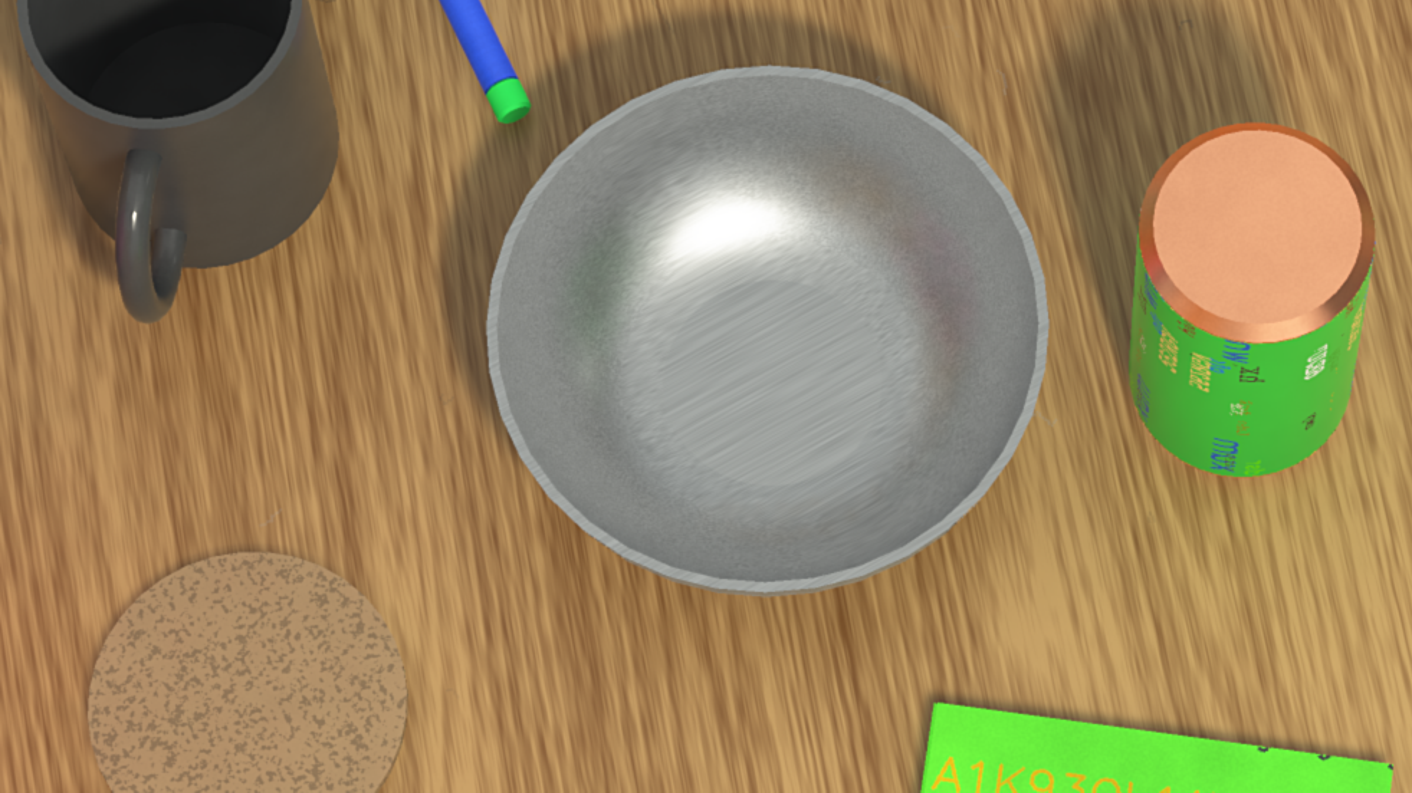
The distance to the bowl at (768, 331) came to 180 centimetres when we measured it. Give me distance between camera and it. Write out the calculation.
Distance from the camera ≈ 180.0 cm, as given
Answer: 180.0 cm
